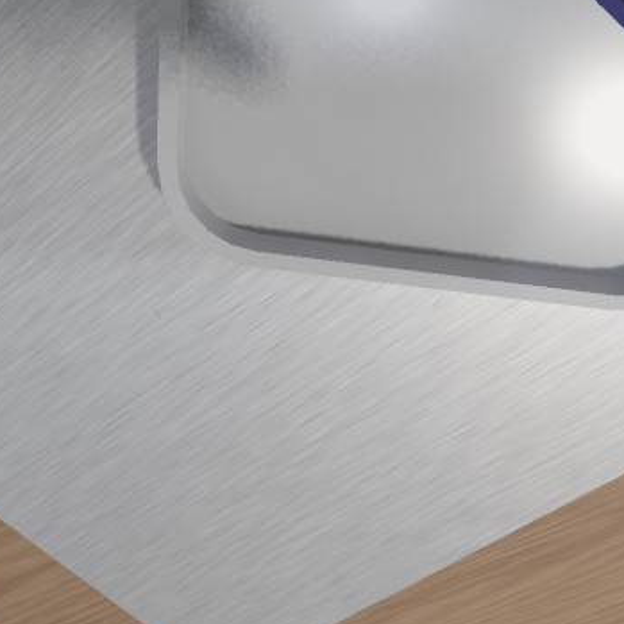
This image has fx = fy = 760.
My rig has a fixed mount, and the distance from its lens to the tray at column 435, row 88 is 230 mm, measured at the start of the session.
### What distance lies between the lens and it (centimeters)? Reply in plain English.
Seen from the camera, the tray at column 435, row 88 lies at a depth of 23 cm.

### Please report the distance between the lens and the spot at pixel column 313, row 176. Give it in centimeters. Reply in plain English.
The camera sees the spot at pixel column 313, row 176 at a depth of 24.4 cm.

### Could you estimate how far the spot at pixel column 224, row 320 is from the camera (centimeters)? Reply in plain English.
Seen from the camera, the spot at pixel column 224, row 320 lies at a depth of 27.3 cm.

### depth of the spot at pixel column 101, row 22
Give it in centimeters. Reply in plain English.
Along the camera's viewing axis, the spot at pixel column 101, row 22 is 22.6 cm out.

